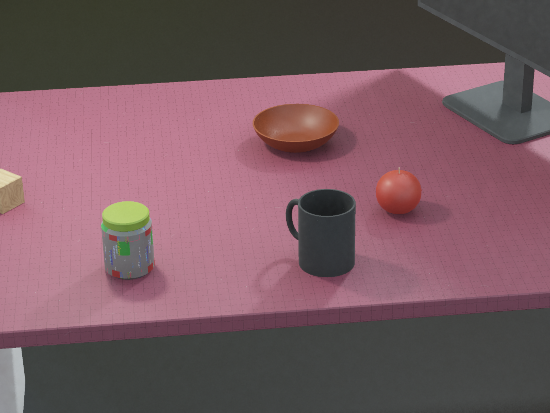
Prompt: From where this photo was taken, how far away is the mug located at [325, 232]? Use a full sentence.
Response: The mug located at [325, 232] is at a depth of 218cm.

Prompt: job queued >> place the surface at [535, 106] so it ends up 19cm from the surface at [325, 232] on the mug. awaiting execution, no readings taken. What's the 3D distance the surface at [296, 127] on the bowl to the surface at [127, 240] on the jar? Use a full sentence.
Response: The direct distance between the surface at [296, 127] on the bowl and the surface at [127, 240] on the jar works out to 57cm.

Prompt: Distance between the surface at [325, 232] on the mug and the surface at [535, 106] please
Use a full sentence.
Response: The 3D distance between the surface at [325, 232] on the mug and the surface at [535, 106] comes to 71cm.

